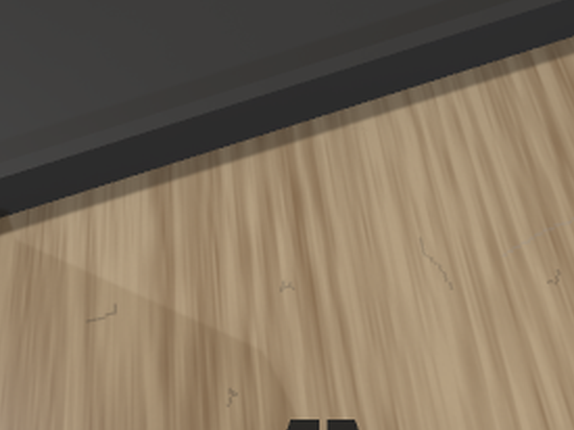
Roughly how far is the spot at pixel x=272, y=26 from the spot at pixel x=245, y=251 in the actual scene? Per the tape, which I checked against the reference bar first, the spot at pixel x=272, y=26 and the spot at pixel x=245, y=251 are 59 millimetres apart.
59 millimetres

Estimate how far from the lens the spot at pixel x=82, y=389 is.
130 millimetres

